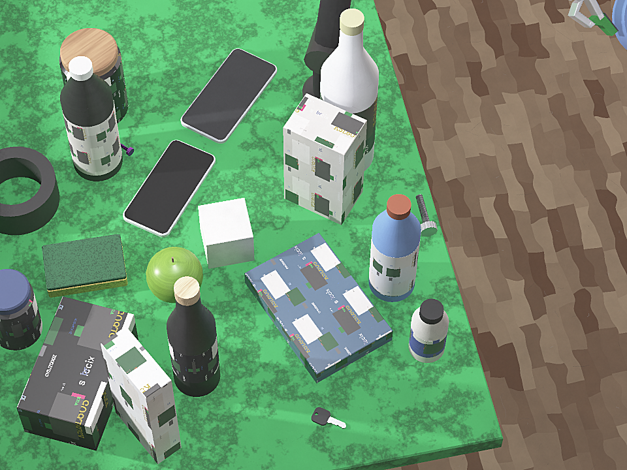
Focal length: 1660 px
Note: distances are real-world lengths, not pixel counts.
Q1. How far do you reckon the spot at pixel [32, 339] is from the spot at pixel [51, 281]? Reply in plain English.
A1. The vector from the spot at pixel [32, 339] to the spot at pixel [51, 281] has a length of 8 cm.

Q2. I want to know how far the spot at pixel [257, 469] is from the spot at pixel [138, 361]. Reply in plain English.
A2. Between the spot at pixel [257, 469] and the spot at pixel [138, 361], the distance is 24 cm.

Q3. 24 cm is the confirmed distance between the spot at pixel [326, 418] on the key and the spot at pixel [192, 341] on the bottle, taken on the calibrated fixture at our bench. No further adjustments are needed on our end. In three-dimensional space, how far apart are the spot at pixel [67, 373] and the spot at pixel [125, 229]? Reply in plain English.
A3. The vector from the spot at pixel [67, 373] to the spot at pixel [125, 229] has a length of 29 cm.

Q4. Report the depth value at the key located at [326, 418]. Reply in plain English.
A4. Along the camera's viewing axis, the key located at [326, 418] is 231 cm out.

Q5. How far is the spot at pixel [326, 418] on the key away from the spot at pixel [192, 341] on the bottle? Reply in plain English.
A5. Taking depth into account, the spot at pixel [326, 418] on the key and the spot at pixel [192, 341] on the bottle are 24 cm apart.

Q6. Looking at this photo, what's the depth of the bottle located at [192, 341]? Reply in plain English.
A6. The camera is separated from the bottle located at [192, 341] by 220 cm.

